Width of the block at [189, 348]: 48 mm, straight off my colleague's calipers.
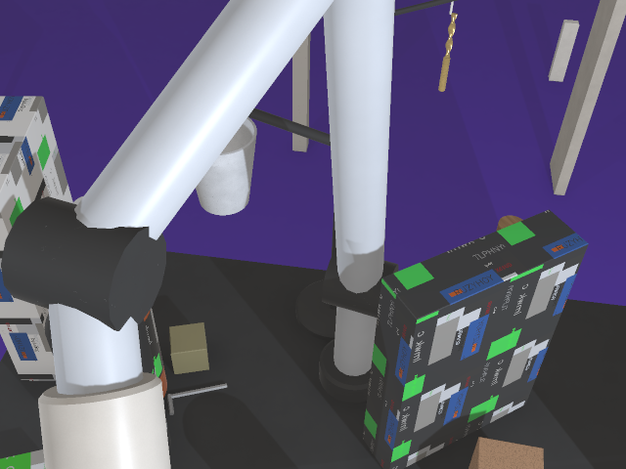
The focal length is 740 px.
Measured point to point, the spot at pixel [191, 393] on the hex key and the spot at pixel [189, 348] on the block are 59 mm apart.
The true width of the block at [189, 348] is 48 mm.
